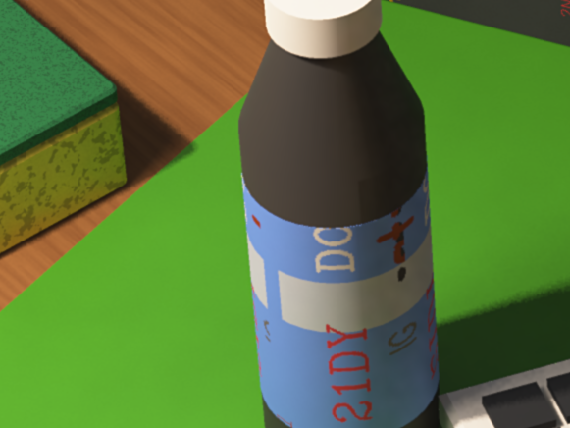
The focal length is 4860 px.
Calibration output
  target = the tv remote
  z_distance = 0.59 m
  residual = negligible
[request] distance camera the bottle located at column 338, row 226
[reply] about 1.27 m
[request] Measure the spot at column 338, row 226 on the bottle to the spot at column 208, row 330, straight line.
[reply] about 0.12 m
